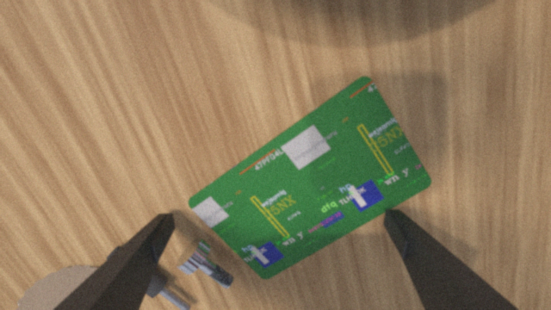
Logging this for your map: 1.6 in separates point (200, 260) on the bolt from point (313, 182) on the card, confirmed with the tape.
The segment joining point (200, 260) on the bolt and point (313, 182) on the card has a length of 1.6 in.
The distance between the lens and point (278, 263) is 3.7 in.
